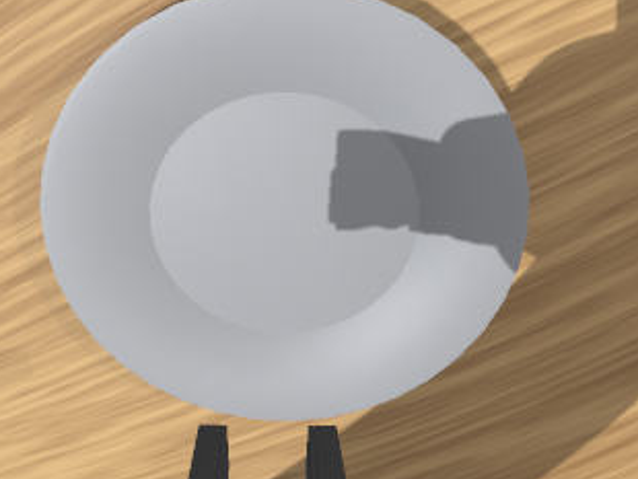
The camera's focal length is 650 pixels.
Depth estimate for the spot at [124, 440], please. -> 27.9 centimetres
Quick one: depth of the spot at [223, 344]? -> 24.2 centimetres
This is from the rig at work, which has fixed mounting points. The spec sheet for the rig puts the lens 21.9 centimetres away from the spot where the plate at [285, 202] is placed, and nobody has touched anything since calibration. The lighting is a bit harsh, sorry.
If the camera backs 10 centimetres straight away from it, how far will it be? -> 31.9 centimetres
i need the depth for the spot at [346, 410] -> 25.1 centimetres
